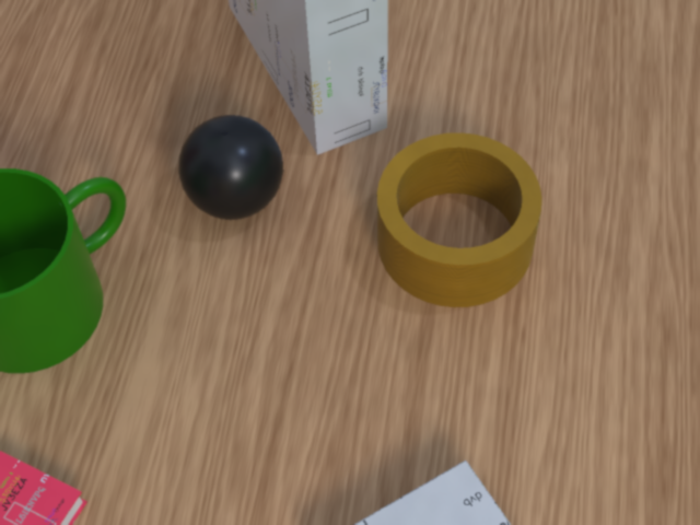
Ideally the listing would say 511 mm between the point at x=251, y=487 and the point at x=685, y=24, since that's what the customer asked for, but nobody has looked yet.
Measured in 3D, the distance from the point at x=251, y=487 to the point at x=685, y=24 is 463 mm.
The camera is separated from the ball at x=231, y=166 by 695 mm.
